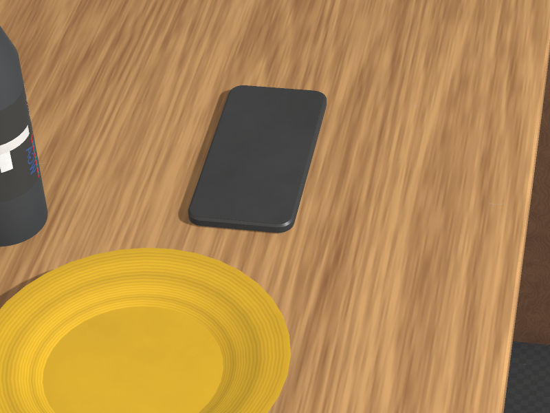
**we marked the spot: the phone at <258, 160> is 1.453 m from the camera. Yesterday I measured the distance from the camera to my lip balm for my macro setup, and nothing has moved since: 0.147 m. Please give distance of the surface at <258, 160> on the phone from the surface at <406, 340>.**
It comes to 0.244 m.

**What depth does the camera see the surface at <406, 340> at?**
It's 1.294 m away.

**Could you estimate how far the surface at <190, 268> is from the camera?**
That's 1.343 m.

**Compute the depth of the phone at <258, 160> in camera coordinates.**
You said it's 1.453 m.

